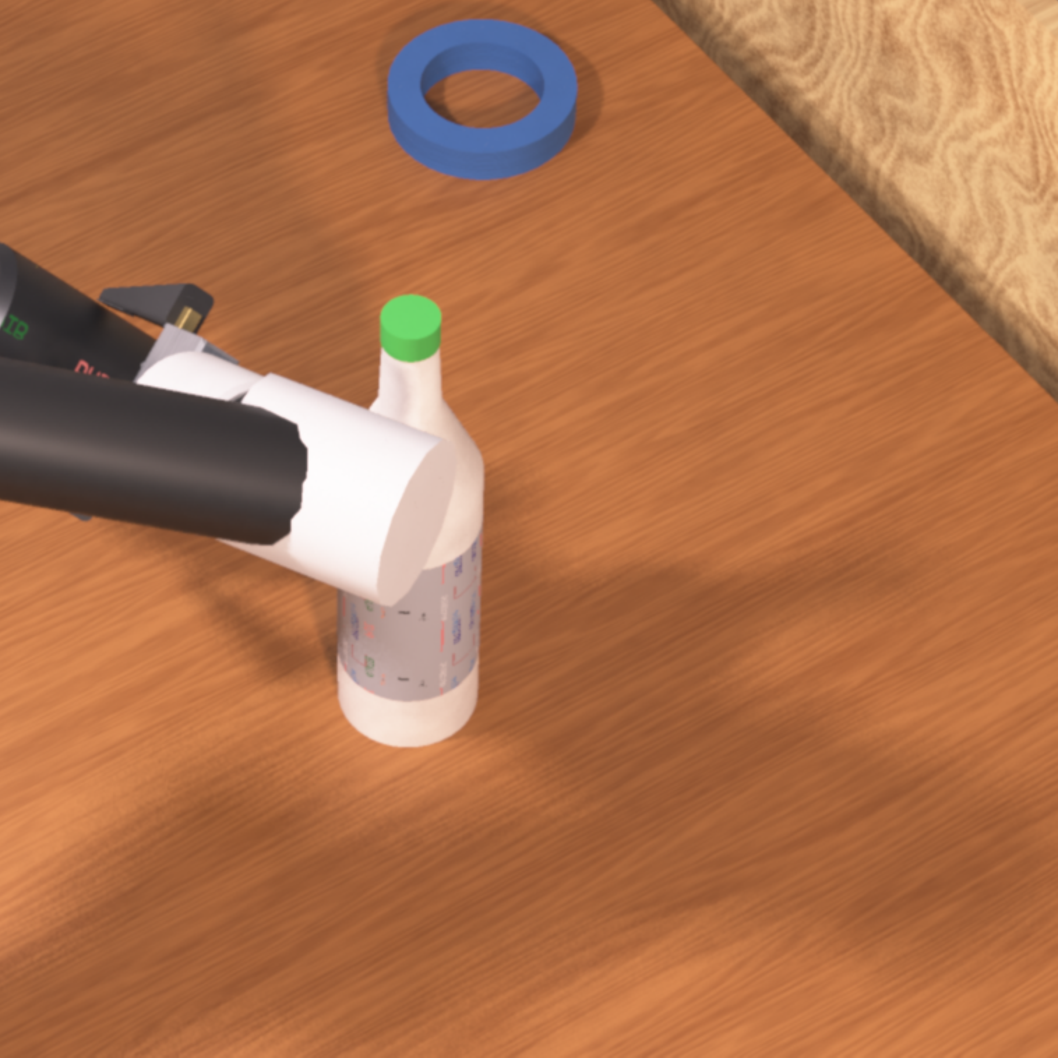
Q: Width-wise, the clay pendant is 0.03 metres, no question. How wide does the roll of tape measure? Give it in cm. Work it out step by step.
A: Depth: about 262.3 cm
Edges: (388, 99), (575, 99)
Size in pixels = 575 - 388 = 187 px
Focal length: about 4320 px
True size = depth * size in pixels / focal length = 262.3 * 187 / 4320 = 11.4 cm
